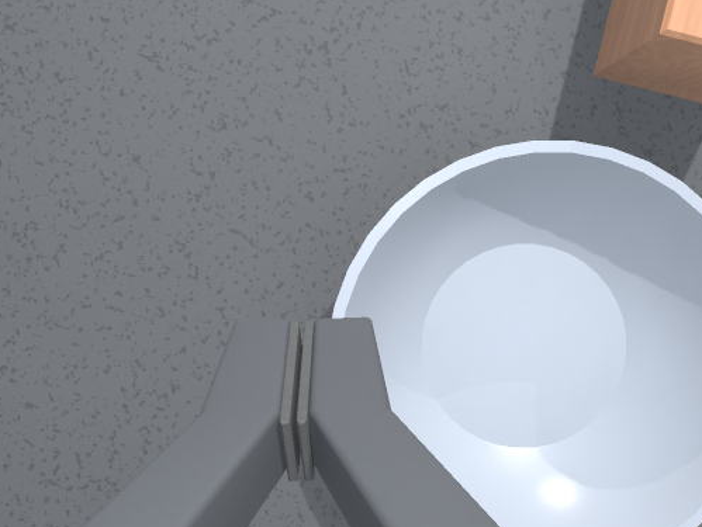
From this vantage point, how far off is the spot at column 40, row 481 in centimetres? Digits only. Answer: 21.4
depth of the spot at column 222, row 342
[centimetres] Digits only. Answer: 21.2
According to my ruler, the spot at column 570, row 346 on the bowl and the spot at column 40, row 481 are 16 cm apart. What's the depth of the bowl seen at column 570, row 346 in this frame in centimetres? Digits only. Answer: 20.8
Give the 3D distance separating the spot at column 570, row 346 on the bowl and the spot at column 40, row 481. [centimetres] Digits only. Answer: 16
